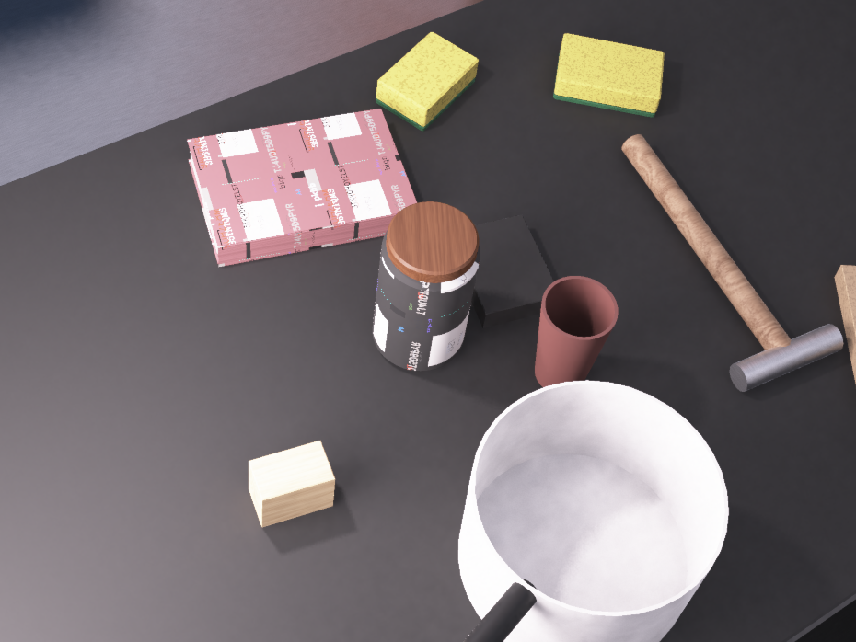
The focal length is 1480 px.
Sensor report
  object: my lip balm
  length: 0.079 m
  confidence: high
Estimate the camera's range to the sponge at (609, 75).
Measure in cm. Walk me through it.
Real size ≈ 10.7 cm
Edge pixels: (558, 65), (661, 85)
Size in pixels = √((661 - 558)² + (85 - 65)²) = 105 px
Distance = focal length · real size / size in pixels = 1480 · 10.7 / 105 = 150.8 cm
